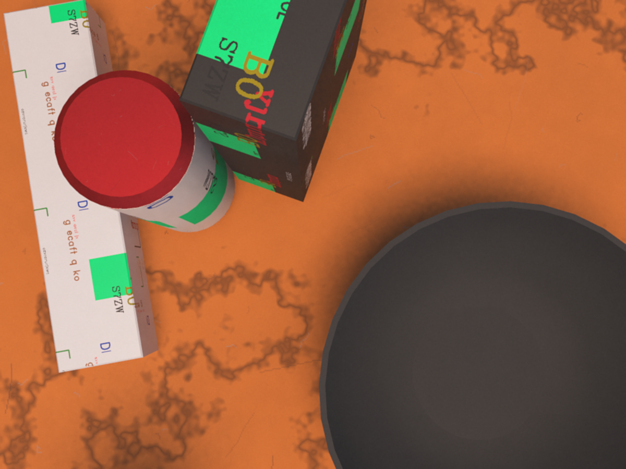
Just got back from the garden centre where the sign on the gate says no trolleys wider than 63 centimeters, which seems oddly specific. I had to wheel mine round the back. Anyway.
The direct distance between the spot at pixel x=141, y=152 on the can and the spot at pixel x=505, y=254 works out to 21 centimeters.
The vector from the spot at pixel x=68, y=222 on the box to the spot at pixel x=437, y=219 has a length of 19 centimeters.
